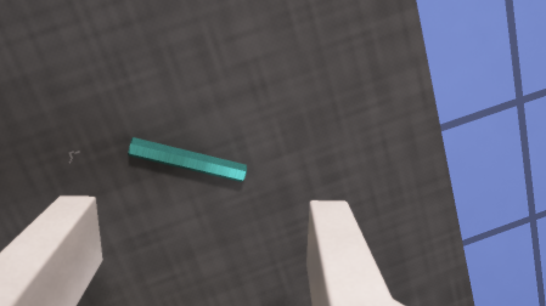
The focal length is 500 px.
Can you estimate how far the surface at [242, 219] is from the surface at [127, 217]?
~1.6 inches.
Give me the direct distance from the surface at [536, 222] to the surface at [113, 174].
~6.8 inches.
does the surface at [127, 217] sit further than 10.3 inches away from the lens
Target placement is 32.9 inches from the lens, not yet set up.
No.
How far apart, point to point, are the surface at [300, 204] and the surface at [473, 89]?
~3 inches.
